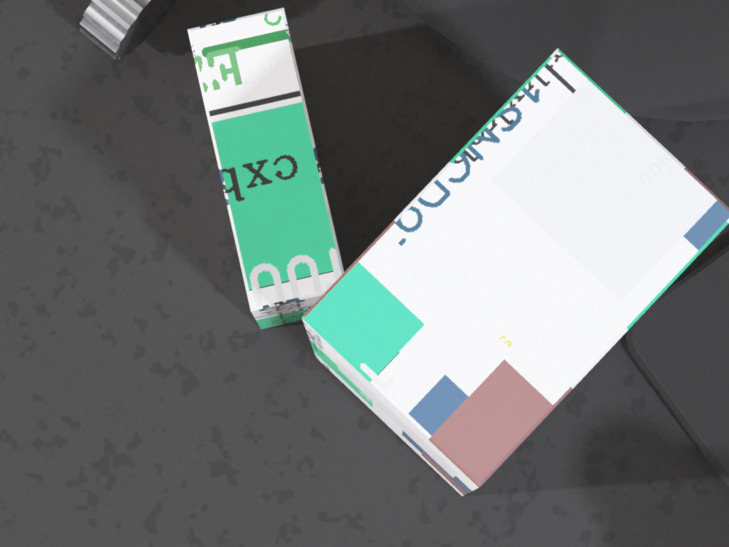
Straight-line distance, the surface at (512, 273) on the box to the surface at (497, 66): 16 cm.
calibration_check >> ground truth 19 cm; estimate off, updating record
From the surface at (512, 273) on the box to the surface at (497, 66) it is 19 cm.
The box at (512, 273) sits 83 cm from the camera.
